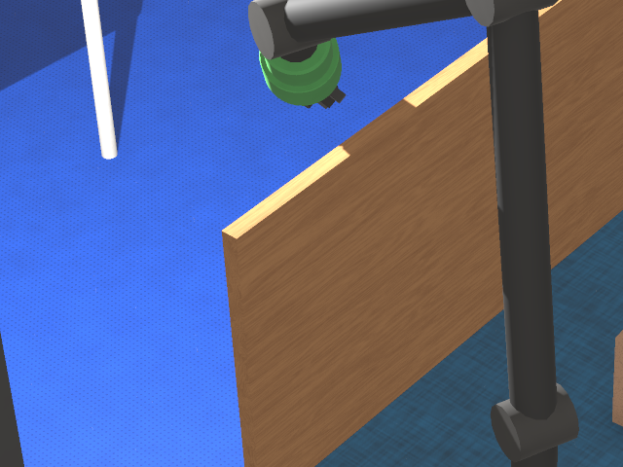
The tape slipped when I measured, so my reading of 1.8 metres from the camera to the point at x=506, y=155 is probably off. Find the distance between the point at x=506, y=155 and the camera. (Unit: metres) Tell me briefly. I'd say 2.14 metres.
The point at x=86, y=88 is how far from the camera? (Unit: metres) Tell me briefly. Somewhere near 4.47 metres.
